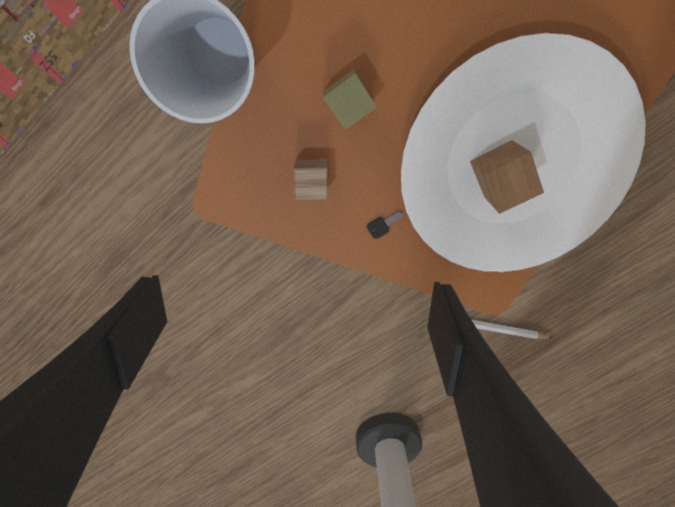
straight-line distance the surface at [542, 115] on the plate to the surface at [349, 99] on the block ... 18 cm
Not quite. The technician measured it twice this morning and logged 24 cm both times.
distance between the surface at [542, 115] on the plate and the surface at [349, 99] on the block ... 24 cm
